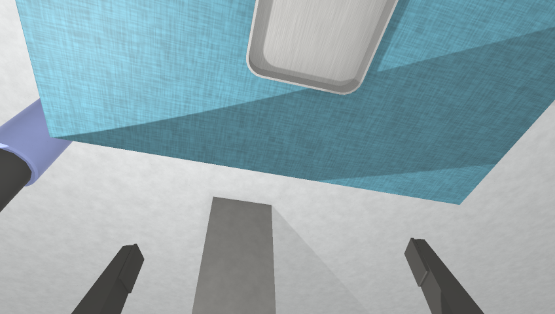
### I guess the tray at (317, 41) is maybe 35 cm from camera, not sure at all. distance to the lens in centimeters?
That's 36.7 cm.

